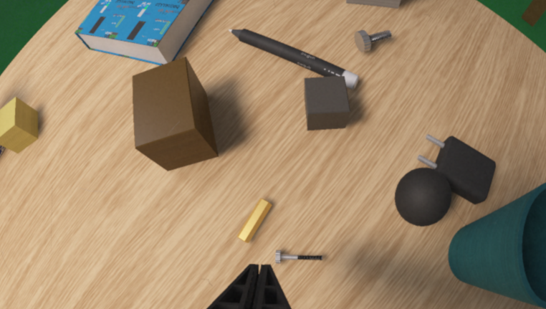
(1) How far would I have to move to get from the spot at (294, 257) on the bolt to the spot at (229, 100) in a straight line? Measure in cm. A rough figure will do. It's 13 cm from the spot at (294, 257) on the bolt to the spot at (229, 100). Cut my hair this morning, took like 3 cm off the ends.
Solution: 13
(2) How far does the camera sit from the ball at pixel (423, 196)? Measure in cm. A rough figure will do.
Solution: 16
